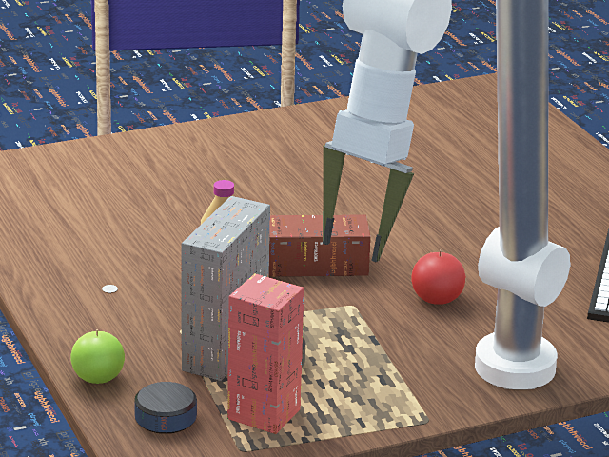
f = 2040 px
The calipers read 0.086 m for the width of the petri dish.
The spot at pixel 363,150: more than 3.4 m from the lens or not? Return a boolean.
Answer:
false
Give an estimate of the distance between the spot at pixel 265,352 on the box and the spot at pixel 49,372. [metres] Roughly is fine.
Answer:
about 0.4 m
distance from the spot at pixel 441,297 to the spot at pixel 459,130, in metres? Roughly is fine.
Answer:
about 0.6 m
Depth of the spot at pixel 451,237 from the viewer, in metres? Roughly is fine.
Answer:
about 3.3 m
